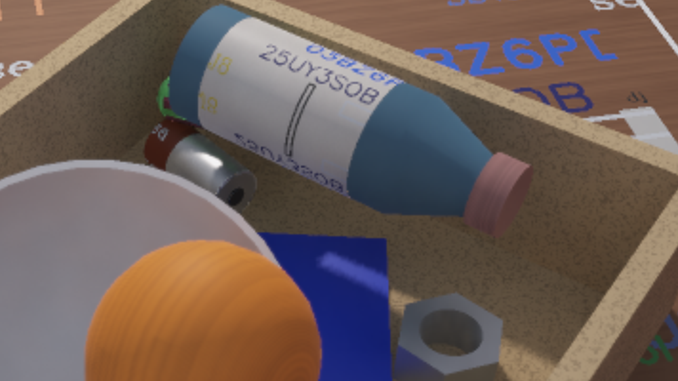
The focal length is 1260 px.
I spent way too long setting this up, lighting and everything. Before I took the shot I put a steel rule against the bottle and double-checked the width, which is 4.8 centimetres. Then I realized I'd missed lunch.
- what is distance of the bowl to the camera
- 46.4 centimetres.
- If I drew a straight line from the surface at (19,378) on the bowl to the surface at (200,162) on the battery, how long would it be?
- 14.6 centimetres.
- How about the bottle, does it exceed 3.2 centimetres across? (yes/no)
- Yes.
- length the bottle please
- 14.7 centimetres.
